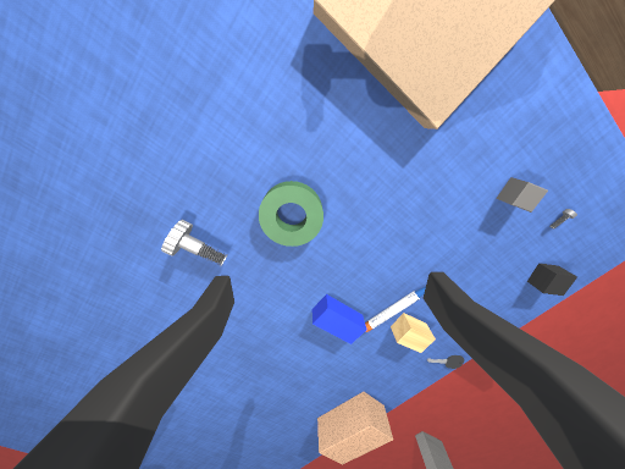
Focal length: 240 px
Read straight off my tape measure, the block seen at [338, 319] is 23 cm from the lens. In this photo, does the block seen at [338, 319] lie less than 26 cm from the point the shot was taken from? Yep.
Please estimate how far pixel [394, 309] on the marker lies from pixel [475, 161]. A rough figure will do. 15 cm.
